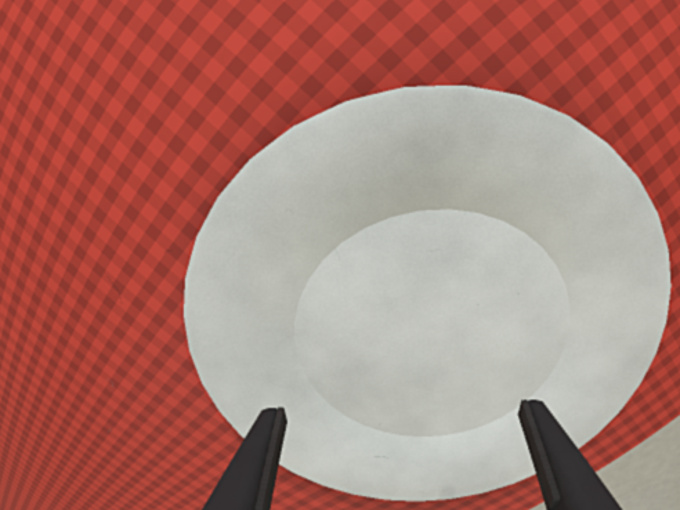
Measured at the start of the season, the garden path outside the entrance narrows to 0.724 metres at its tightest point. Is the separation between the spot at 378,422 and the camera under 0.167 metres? no
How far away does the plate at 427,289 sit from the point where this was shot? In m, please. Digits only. 0.174
